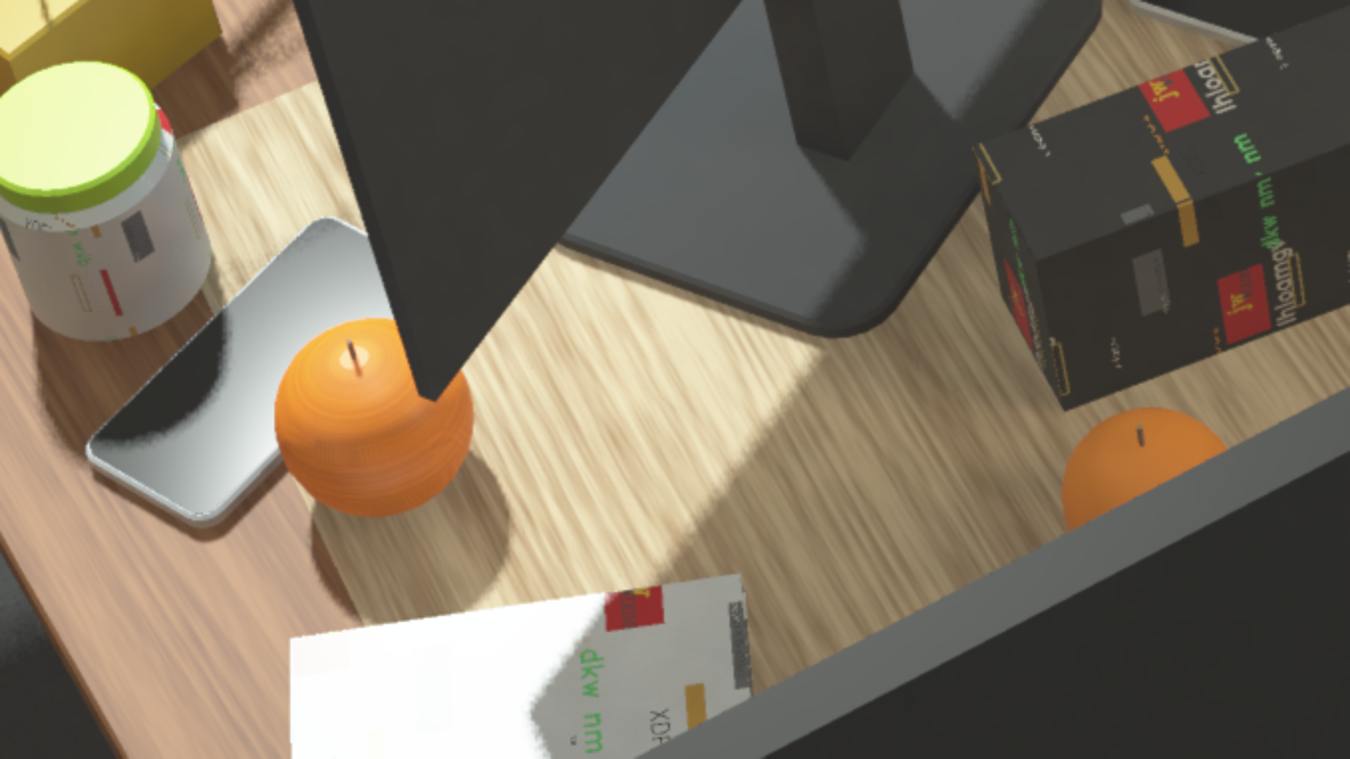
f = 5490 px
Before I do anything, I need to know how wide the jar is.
0.3 feet
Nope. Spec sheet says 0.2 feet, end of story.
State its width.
0.2 feet
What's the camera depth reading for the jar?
5.6 feet
